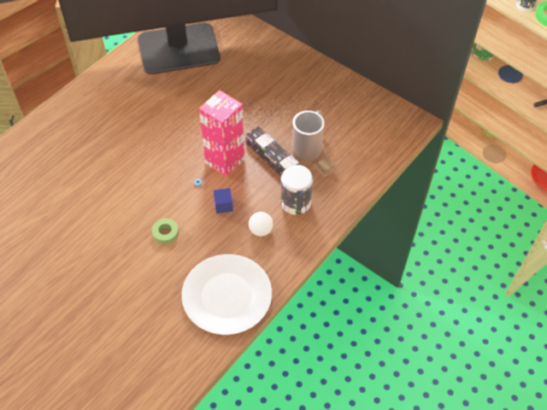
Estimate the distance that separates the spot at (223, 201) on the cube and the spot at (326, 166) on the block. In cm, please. 28
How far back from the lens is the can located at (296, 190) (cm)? 174
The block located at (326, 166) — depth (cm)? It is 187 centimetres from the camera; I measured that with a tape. 187
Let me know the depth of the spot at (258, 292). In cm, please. 169
